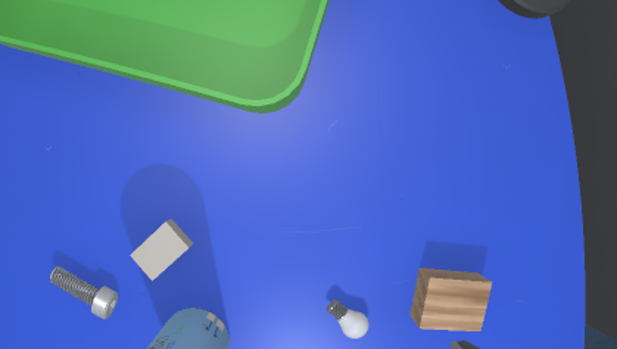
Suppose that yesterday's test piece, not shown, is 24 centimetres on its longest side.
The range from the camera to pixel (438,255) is 32.9 centimetres.
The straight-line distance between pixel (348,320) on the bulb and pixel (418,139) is 14.6 centimetres.
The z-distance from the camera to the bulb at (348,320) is 31.1 centimetres.
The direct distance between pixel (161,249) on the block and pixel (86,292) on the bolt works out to 7.6 centimetres.
